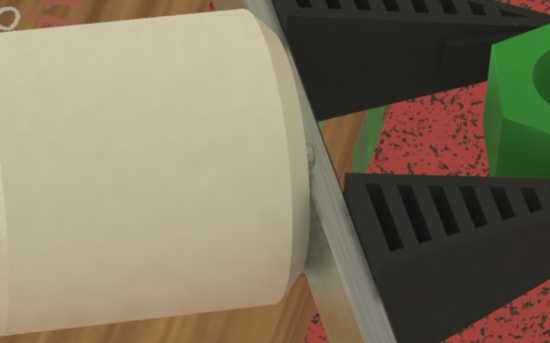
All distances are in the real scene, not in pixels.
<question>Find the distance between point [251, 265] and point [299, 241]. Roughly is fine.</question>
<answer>Roughly 1cm in a straight line.</answer>
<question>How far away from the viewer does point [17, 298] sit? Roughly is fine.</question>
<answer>60cm or so.</answer>
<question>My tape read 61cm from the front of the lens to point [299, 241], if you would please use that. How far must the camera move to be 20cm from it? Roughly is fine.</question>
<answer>It works out to 41cm.</answer>
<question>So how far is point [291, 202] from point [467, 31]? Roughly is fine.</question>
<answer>7cm</answer>
